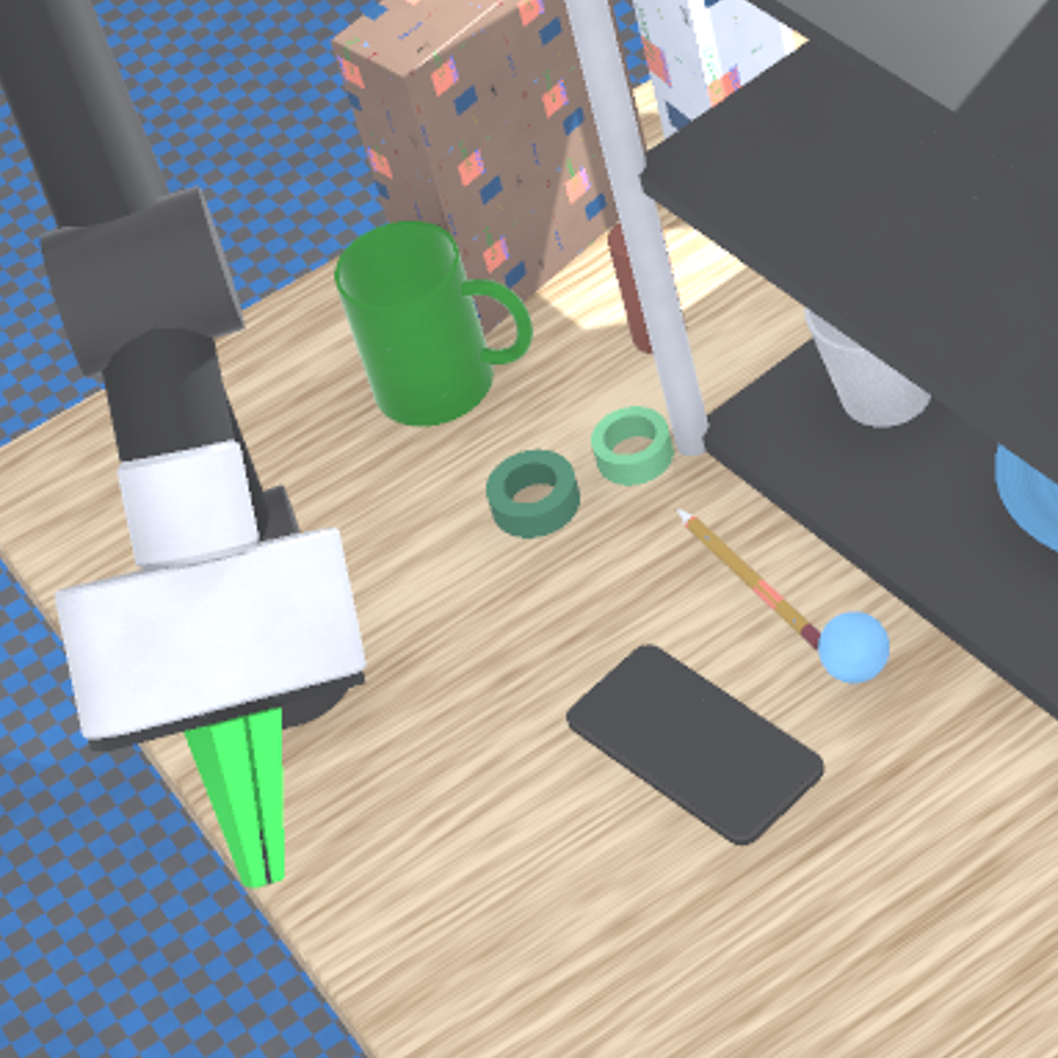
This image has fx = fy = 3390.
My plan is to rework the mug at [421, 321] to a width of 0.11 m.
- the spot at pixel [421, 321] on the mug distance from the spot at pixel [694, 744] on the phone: 0.33 m
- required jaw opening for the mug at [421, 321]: 0.12 m
